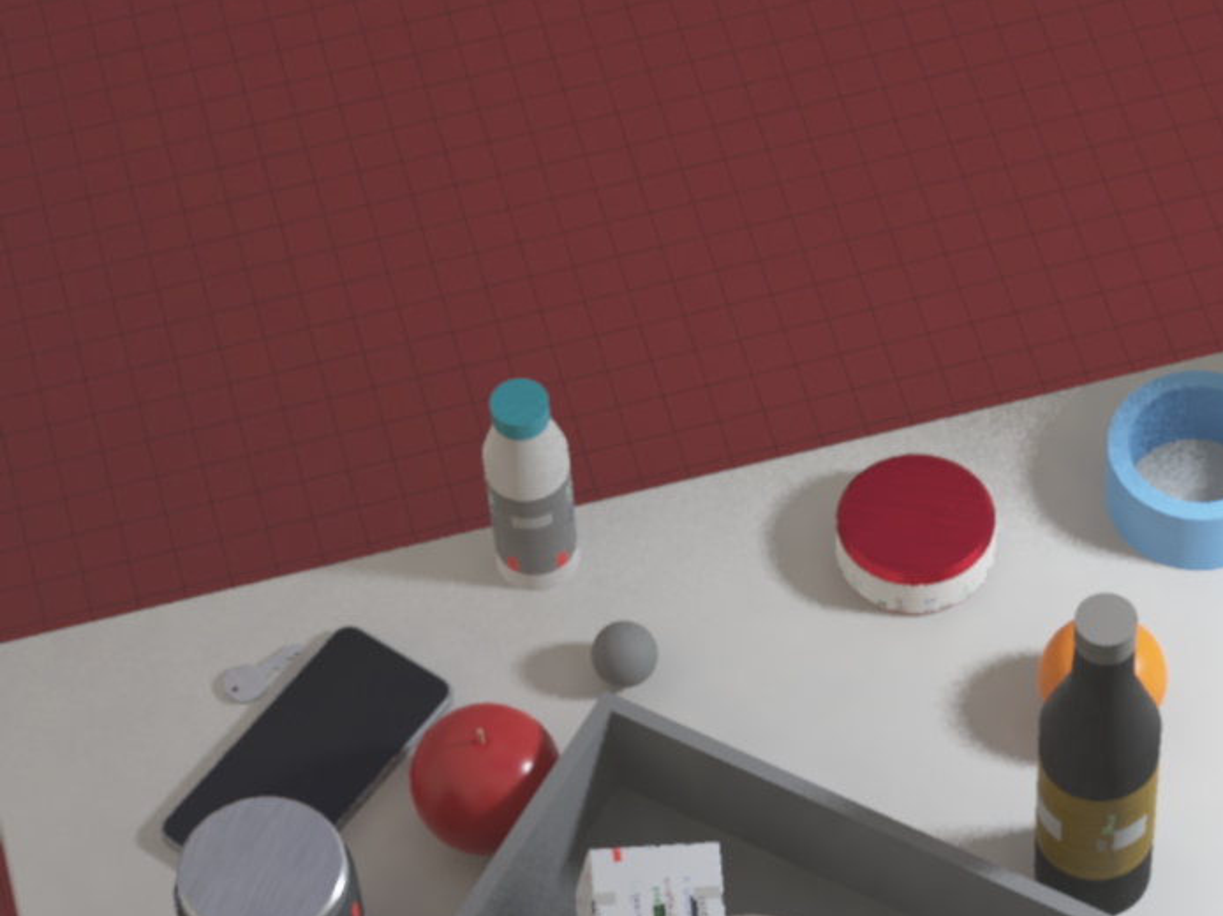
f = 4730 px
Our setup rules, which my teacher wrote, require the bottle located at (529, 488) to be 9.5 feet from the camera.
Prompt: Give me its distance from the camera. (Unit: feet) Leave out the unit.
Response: 8

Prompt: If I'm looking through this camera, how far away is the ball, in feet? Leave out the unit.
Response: 8.1

